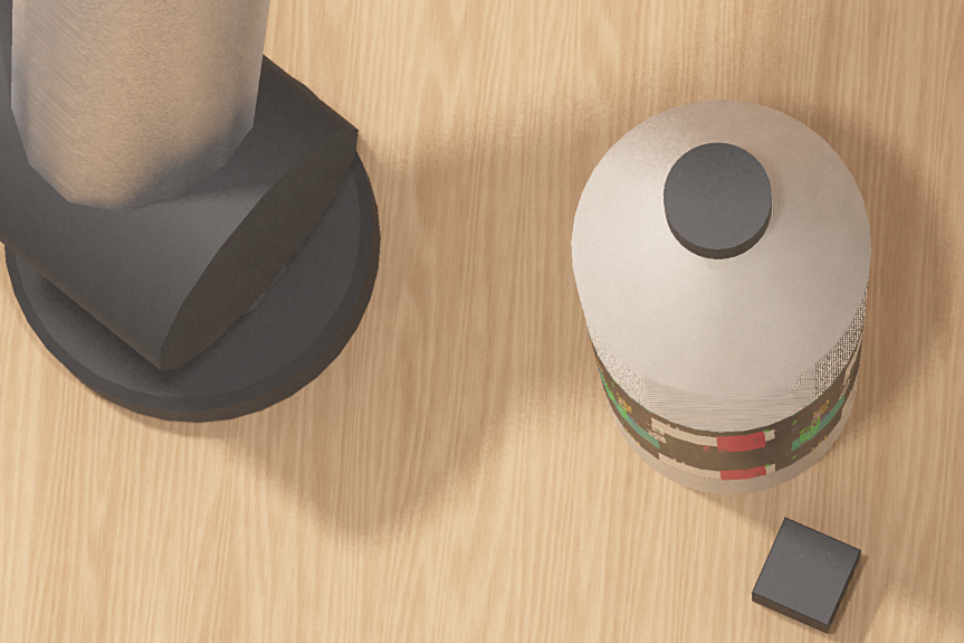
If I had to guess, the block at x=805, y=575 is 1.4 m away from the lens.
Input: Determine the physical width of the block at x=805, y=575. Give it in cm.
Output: The width of the block at x=805, y=575 is 3 centimetres.
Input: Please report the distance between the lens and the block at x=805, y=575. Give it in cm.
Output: The camera is separated from the block at x=805, y=575 by 153 centimetres.
